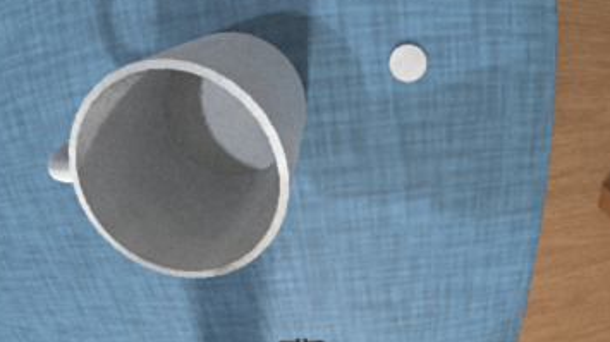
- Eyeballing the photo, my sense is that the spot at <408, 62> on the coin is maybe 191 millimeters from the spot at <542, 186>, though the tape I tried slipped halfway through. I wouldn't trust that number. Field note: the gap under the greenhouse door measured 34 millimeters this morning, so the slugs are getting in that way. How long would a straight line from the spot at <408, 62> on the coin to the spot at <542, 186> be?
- About 120 millimeters
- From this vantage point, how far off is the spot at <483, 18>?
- About 199 millimeters
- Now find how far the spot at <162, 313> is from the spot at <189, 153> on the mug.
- About 140 millimeters
